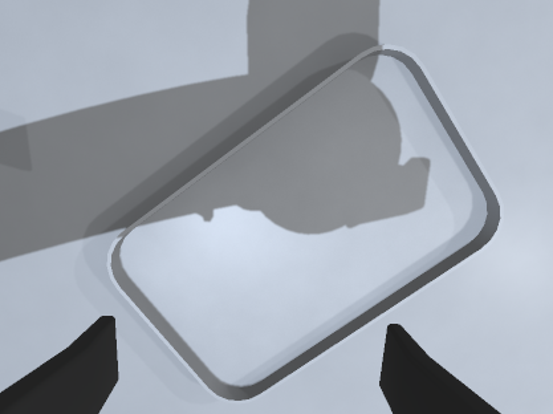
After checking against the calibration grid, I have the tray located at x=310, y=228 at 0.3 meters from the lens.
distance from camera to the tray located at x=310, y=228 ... 0.3 meters
